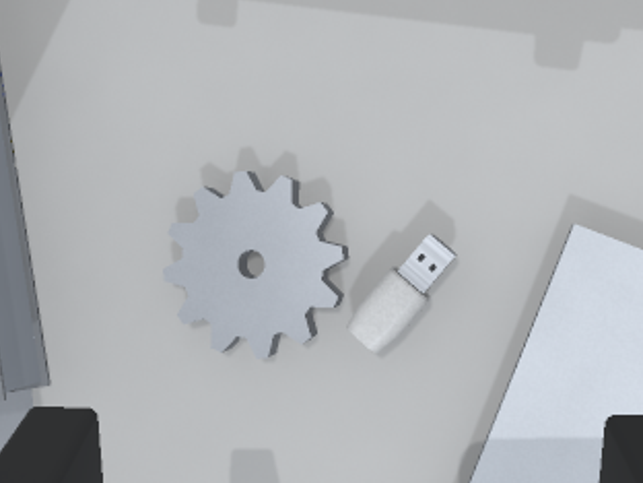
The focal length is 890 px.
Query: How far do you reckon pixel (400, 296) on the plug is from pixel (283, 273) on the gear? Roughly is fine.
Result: 3 cm.
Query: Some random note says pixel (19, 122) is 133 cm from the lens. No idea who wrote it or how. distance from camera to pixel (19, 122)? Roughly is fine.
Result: 24 cm.
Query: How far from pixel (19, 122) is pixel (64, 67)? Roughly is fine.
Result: 2 cm.
